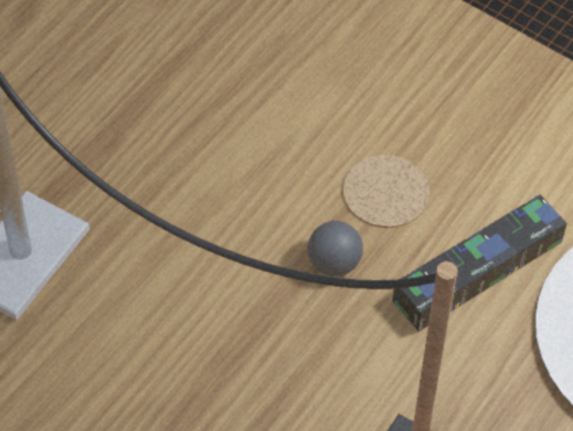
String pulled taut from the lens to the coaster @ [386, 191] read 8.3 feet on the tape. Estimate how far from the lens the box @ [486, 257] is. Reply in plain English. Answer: Depth: 7.9 feet.
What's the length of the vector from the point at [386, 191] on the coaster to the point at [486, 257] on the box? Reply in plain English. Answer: 0.7 feet
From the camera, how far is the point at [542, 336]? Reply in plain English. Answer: 7.8 feet.
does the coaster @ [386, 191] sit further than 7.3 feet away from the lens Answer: Yes
